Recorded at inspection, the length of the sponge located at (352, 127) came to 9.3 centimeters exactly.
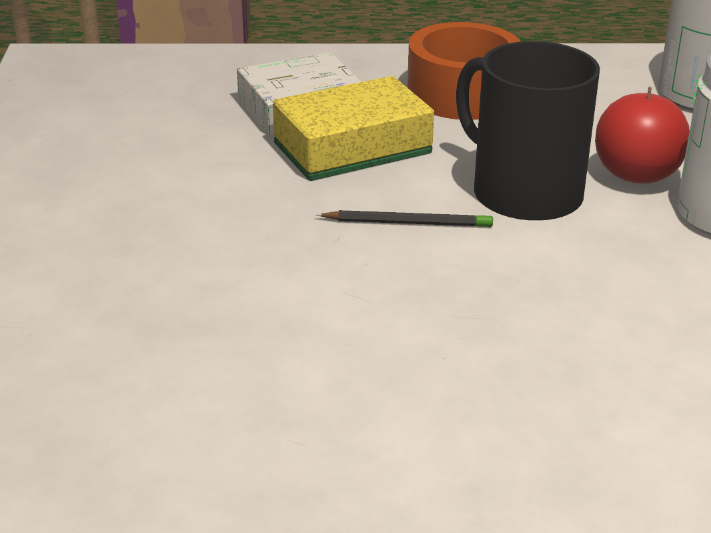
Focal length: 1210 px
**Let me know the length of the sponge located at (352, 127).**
9.3 centimeters.

